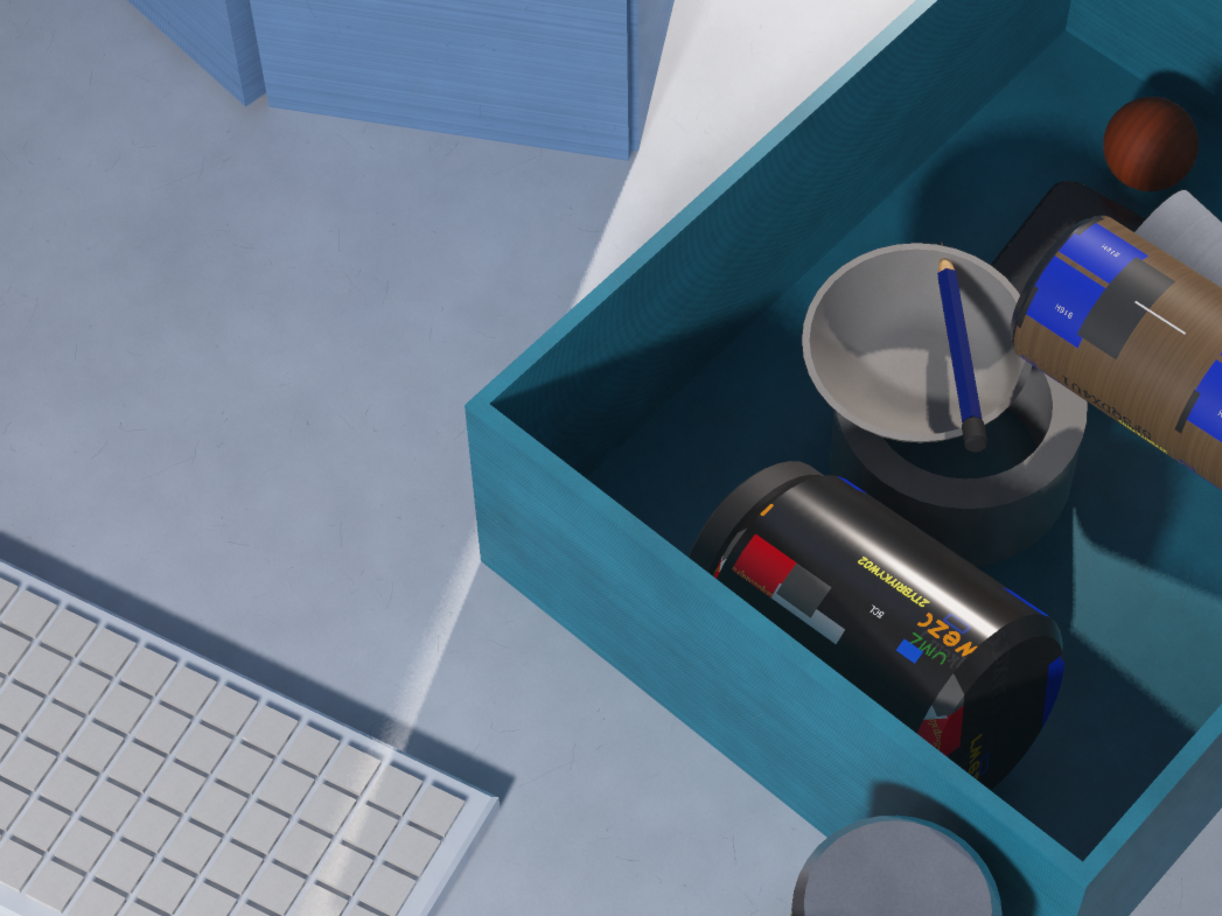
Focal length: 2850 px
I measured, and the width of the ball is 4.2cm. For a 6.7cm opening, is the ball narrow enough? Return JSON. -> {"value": true}
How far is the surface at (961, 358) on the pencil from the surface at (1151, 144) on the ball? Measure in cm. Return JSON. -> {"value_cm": 19.1}
